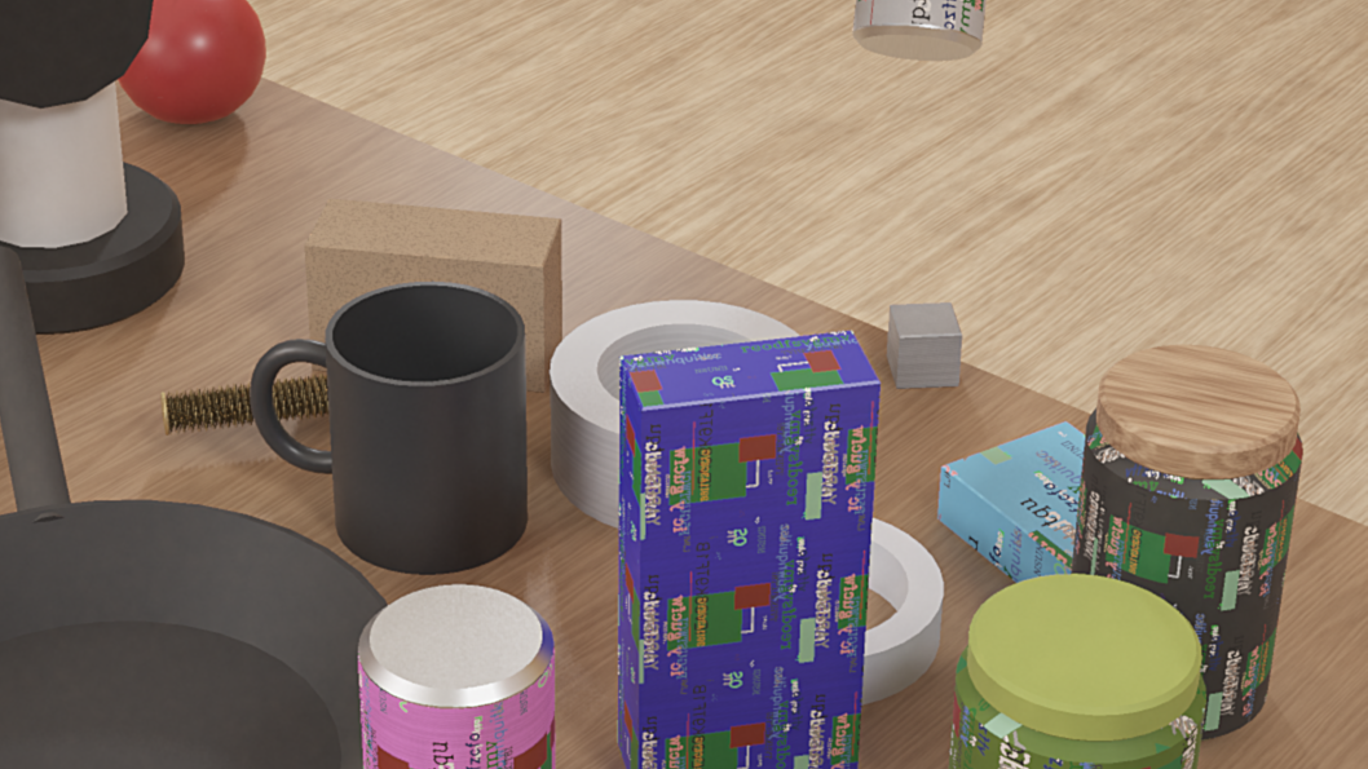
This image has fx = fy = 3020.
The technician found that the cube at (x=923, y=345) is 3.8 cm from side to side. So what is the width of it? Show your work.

Physical span ≈ 3.8 cm (your figure)
So the width is 3.8 cm.
